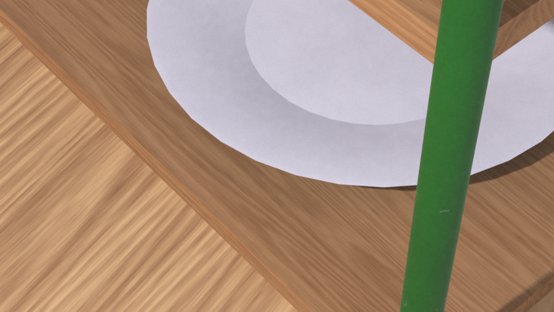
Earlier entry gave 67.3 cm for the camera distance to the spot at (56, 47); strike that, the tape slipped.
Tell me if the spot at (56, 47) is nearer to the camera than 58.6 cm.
Yes
